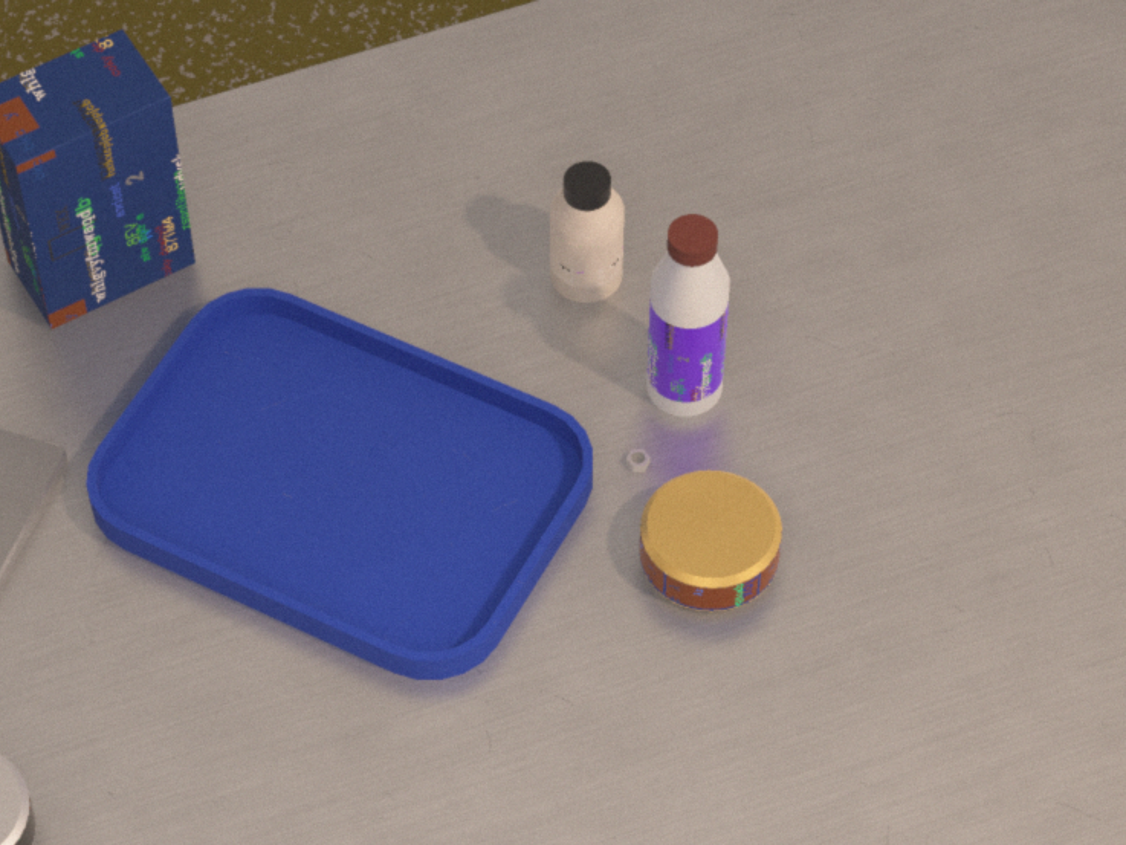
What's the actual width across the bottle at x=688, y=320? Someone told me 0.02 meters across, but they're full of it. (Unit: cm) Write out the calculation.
Distance: about 193.8 cm
Endpoints: (650, 312), (726, 317)
Size in the image = sqrt((726 - 650)^2 + (317 - 312)^2) = 76 px
Focal length: about 3200 px
Real size = distance * size in the image / focal length = 193.8 * 76 / 3200 = 4.6 cm
